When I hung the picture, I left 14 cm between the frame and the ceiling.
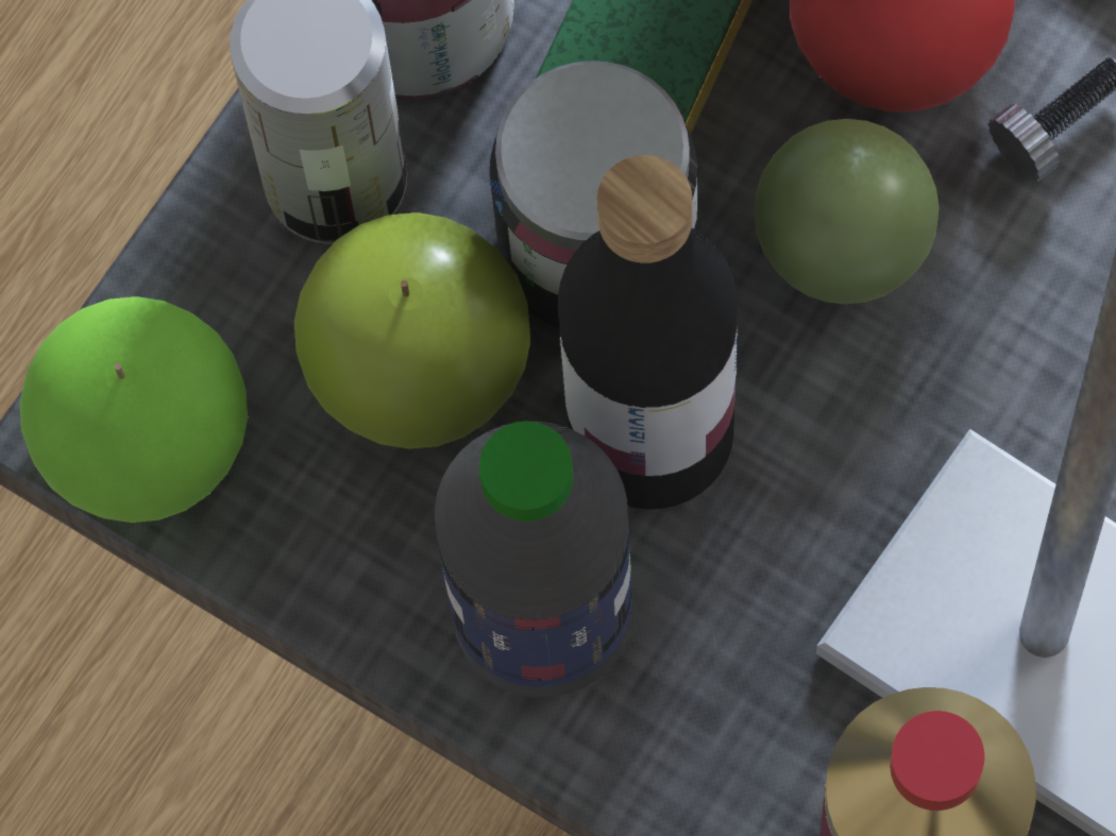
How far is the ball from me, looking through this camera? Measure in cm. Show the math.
True span: about 6.5 cm
Opposite edges: (781, 146), (911, 276)
Apparent span = sqrt((911 - 781)^2 + (276 - 146)^2) = 184 px
Focal length: about 4460 px
Depth = focal length * true span / apparent span = 4460 * 6.5 / 184 = 157.6 cm
